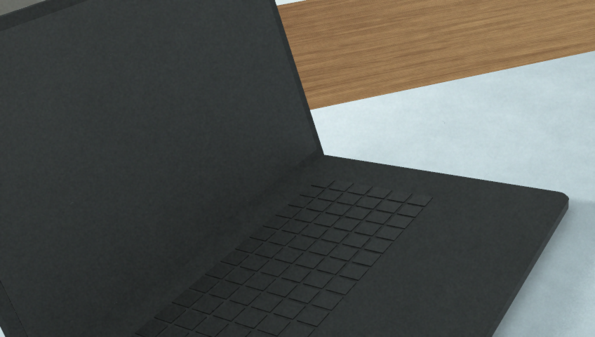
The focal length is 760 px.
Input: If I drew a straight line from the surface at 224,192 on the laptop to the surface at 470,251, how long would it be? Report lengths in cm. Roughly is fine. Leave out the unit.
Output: 20
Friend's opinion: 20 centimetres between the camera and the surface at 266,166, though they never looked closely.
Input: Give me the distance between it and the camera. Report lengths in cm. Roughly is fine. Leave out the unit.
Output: 67
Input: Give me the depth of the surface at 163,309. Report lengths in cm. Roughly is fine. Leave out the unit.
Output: 53
